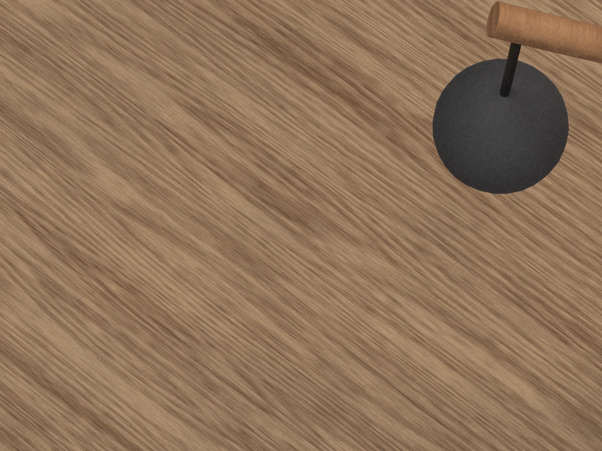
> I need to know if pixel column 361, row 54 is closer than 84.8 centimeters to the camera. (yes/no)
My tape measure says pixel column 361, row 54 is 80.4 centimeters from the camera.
yes
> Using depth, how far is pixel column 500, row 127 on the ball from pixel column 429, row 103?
29 centimeters
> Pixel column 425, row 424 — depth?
73.4 centimeters
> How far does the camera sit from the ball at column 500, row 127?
50.6 centimeters
